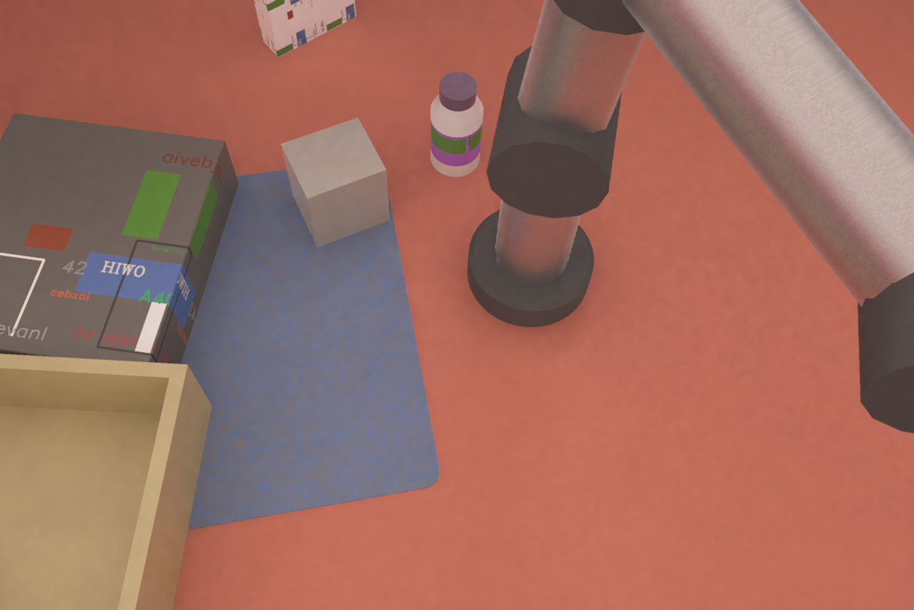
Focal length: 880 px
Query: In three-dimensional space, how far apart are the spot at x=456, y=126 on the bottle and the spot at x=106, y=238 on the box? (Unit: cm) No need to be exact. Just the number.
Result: 28
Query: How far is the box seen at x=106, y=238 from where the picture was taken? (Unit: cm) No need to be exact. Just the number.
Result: 65
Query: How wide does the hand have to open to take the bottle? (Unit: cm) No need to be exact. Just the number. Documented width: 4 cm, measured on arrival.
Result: 4
